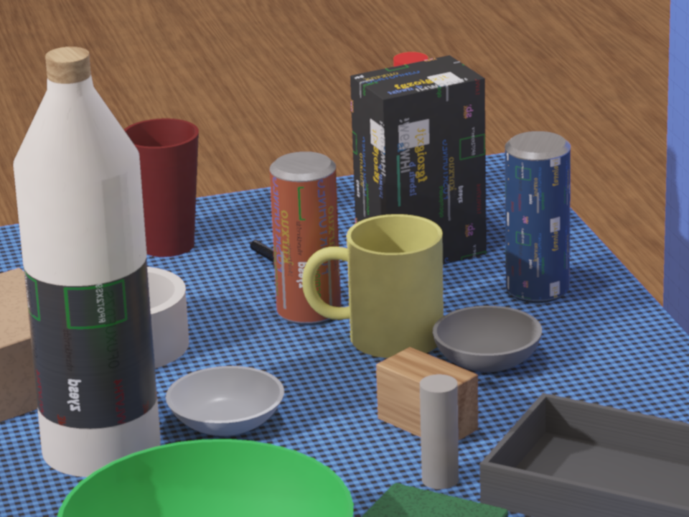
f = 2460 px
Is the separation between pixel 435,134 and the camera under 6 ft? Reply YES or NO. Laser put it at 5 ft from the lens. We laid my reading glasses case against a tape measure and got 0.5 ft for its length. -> YES
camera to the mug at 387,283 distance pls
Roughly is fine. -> ~5 ft
